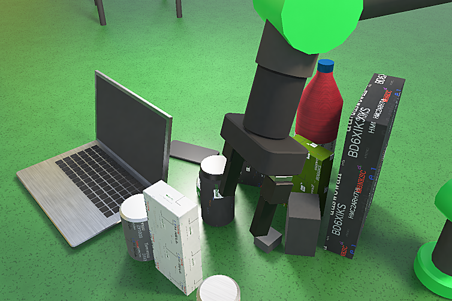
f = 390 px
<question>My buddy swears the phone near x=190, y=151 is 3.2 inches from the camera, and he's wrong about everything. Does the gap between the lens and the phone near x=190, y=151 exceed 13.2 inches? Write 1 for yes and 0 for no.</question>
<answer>1</answer>
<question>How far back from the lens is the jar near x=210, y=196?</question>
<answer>29.7 inches.</answer>
